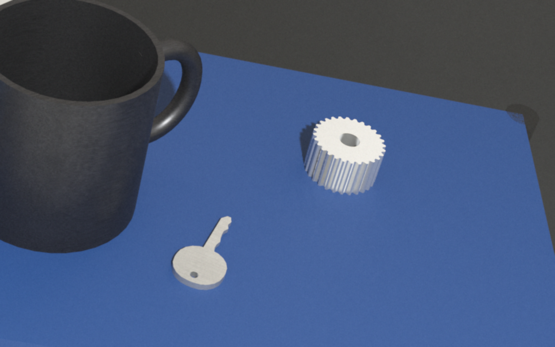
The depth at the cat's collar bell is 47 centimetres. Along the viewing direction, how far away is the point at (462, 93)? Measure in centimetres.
118.5 centimetres
